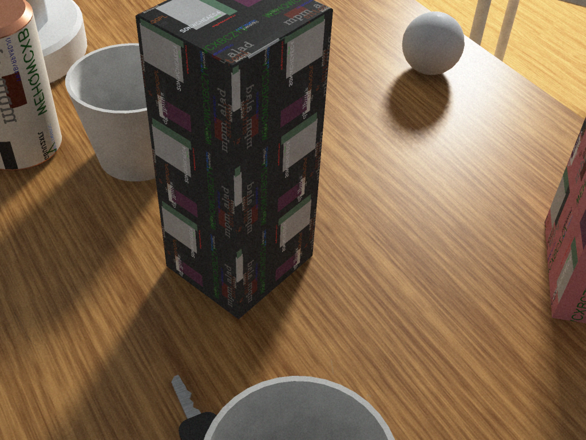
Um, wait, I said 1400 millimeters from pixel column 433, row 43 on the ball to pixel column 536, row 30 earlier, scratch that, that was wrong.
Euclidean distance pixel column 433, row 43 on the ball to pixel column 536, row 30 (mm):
1771
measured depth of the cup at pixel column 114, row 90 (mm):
593
